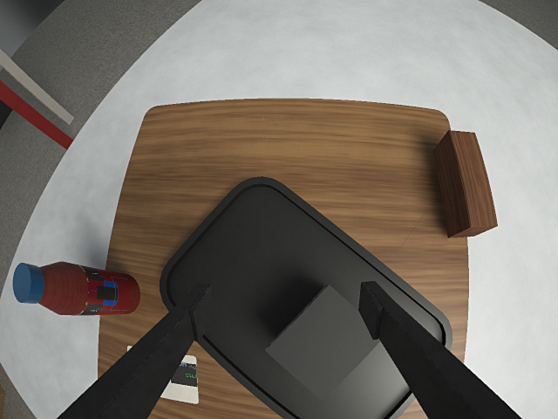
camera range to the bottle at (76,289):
17 cm
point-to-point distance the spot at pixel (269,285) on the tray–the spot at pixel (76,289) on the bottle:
17.2 cm
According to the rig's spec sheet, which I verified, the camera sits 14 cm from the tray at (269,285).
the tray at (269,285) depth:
14 cm
